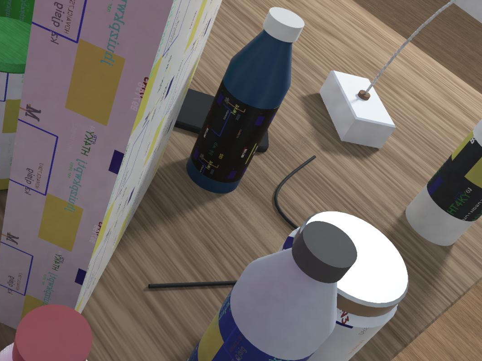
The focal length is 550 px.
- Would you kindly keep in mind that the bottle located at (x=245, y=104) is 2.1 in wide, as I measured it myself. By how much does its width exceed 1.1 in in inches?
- That would be 1 in.
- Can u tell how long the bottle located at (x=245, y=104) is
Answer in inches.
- 7 in end to end.
